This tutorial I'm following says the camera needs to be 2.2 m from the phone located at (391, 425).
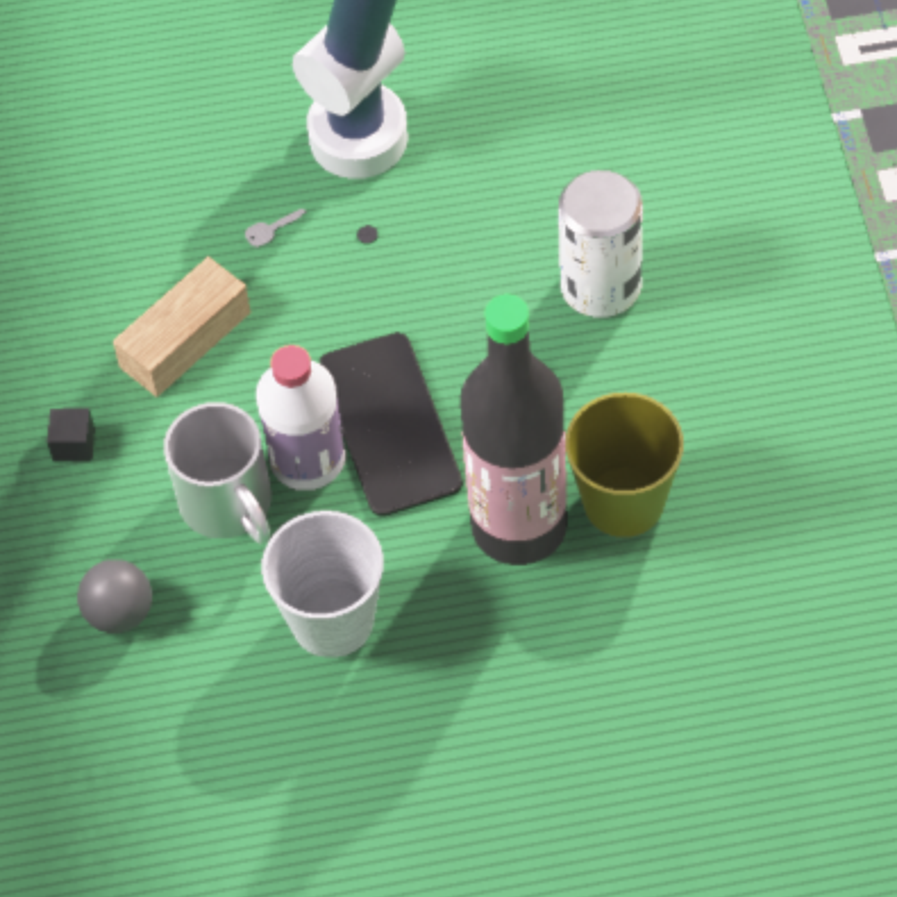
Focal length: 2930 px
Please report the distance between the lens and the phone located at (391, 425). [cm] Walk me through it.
True size ≈ 7.5 cm
Edges: (347, 439), (434, 407)
Size in the image = √((434 − 347)² + (439 − 407)²) = 93 px
Distance from the camera = focal length × true size / size in the image = 2930 × 7.5 / 93 = 236.3 cm
